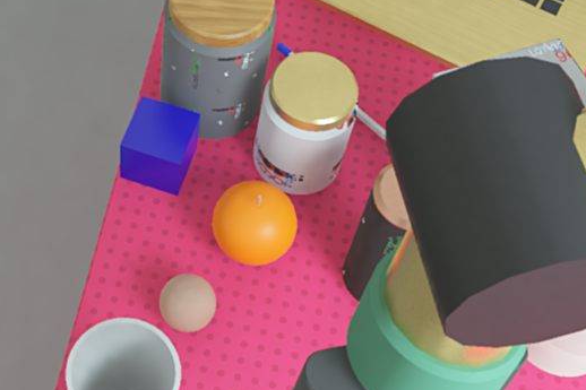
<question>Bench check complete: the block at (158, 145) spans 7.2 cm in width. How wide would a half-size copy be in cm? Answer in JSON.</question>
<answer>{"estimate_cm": 3.6}</answer>
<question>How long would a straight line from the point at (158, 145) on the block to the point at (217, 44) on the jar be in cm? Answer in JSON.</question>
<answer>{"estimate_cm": 12.6}</answer>
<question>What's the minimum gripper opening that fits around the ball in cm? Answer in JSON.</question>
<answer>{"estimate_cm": 5.1}</answer>
